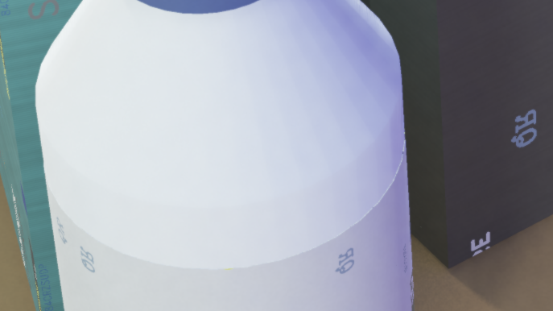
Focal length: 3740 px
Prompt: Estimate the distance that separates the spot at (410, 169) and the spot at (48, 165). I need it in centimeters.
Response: 10.8

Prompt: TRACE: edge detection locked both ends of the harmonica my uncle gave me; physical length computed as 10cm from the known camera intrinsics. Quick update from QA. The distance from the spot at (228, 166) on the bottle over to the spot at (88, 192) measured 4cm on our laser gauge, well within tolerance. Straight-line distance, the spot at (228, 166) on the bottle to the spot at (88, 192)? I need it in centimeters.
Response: 4

